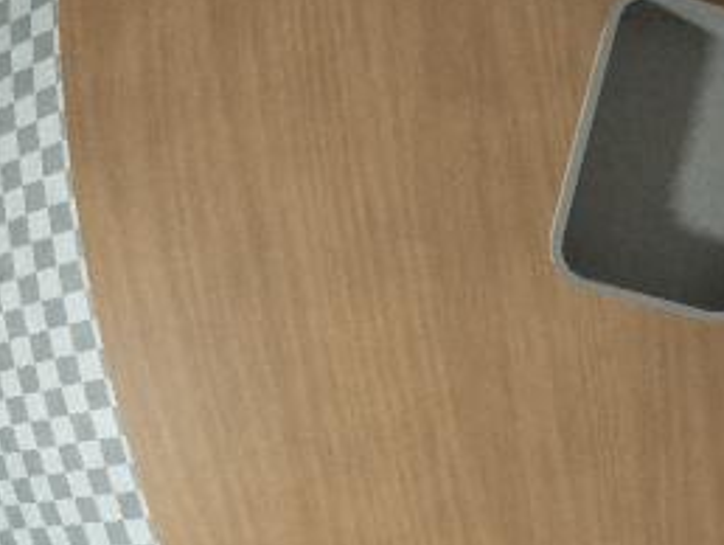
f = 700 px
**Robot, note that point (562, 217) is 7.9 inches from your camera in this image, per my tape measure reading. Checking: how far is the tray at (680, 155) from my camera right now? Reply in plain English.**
Seen from the camera, the tray at (680, 155) lies at a depth of 8.2 inches.

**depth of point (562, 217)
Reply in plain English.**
The depth of point (562, 217) is 7.9 inches.

